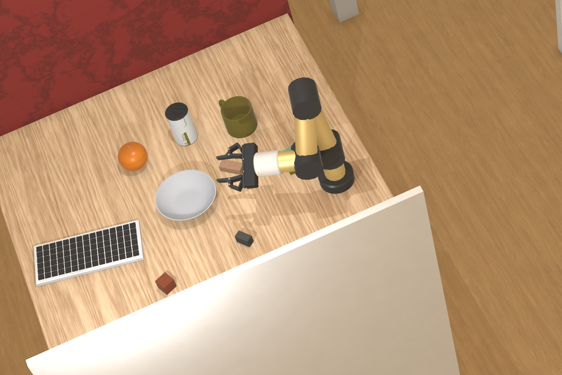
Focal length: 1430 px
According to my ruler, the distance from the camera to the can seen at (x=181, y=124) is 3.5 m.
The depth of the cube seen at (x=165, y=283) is 3.29 m.
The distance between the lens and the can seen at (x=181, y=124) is 3.5 m.
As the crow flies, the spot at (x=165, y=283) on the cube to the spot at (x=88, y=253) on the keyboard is 0.24 m.
